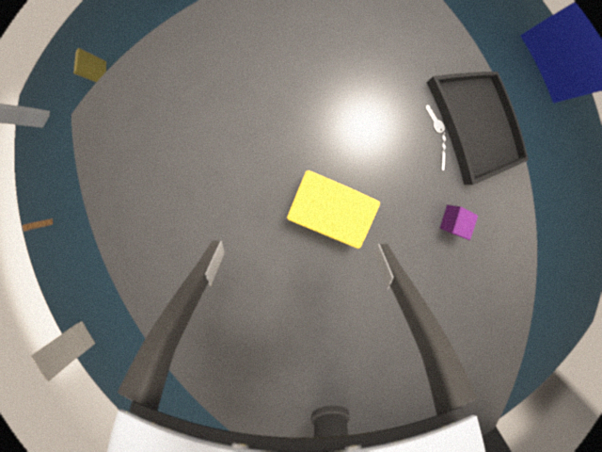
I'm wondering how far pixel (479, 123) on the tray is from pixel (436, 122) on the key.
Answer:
9.7 cm.
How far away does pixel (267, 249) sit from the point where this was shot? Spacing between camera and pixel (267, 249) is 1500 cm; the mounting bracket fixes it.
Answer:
1500 cm can't be right. It looks like about 31.7 cm.
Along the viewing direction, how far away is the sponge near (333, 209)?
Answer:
26.2 cm.
